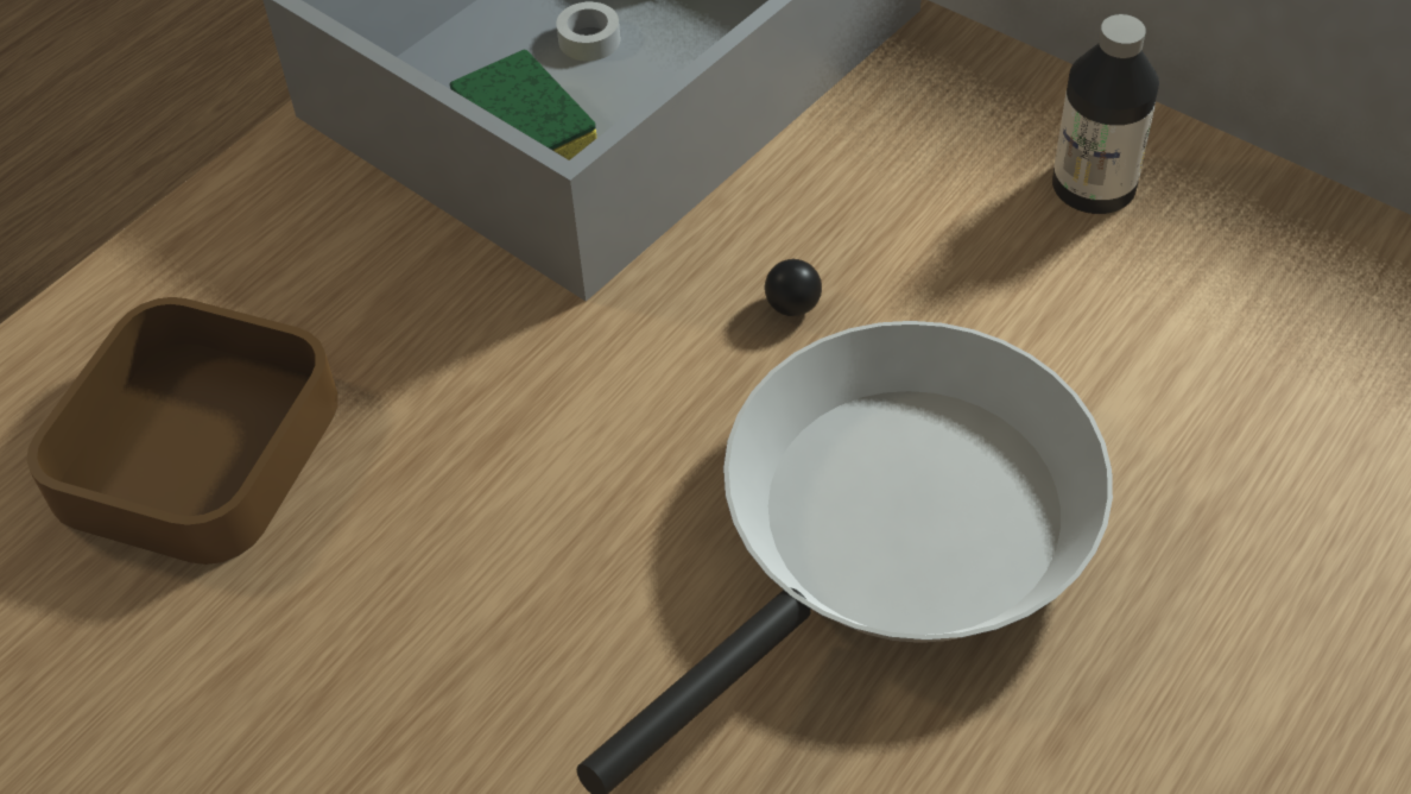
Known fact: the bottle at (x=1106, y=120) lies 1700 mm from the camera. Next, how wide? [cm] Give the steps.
Distance = 170.0 cm, as given
Opposite edges: (1064, 105), (1150, 122)
Size in the image = sqrt((1150 - 1064)**2 + (122 - 105)**2) = 88 px
Focal length ~ 1790 px
Physical size = distance * size in the image / focal length = 170.0 * 88 / 1790 = 8.4 cm
